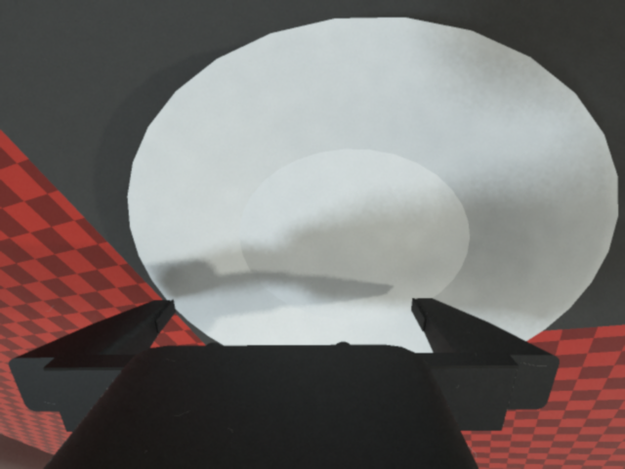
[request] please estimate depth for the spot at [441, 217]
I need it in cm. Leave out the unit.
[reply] 11.6
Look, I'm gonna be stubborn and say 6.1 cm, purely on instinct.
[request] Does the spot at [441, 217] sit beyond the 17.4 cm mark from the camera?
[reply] Nope
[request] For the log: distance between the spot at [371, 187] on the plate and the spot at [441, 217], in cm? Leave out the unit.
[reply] 3
